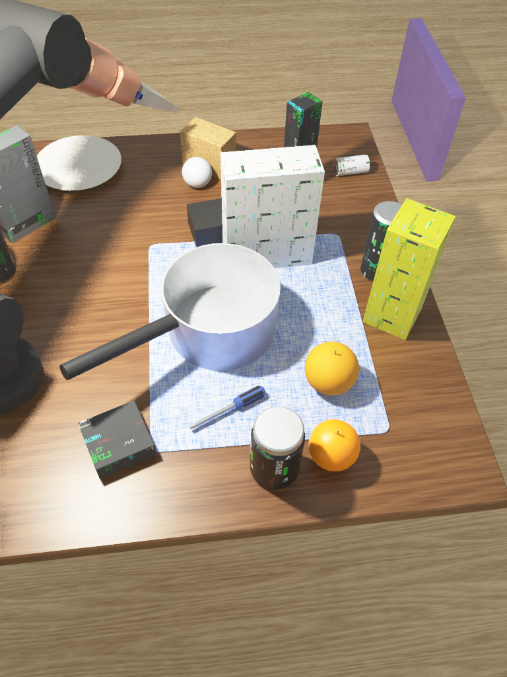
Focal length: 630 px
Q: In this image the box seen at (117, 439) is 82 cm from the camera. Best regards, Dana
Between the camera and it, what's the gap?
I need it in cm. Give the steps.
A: Distance ≈ 82.0 cm, as given
Answer: 82.0 cm
